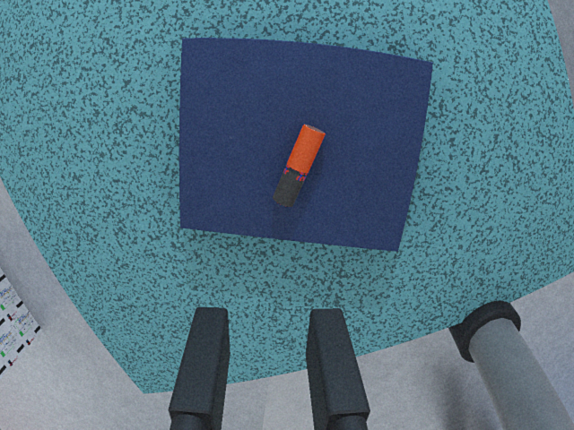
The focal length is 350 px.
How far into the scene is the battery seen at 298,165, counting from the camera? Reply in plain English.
That's 26.2 cm.
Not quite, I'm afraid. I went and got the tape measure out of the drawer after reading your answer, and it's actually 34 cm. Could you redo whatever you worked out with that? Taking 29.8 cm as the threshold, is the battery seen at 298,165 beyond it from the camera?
Yes
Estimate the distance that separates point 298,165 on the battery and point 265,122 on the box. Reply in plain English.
I get 5.8 cm.
